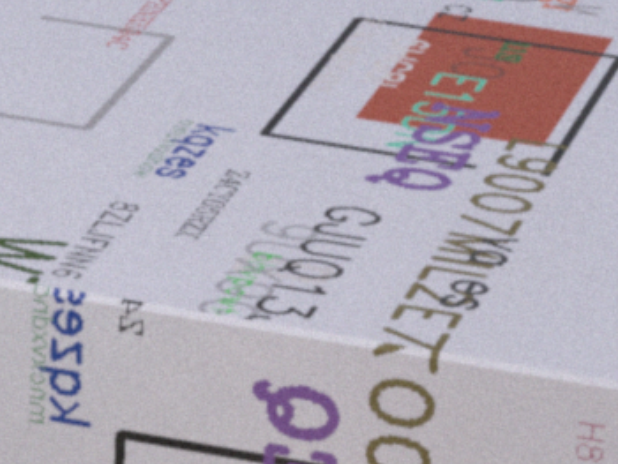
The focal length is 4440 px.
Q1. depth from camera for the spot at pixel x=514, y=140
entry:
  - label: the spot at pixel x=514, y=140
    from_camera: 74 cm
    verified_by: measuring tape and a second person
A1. The spot at pixel x=514, y=140 is at a depth of 74 cm.

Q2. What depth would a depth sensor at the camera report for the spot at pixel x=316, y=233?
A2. The camera is separated from the spot at pixel x=316, y=233 by 69.9 cm.

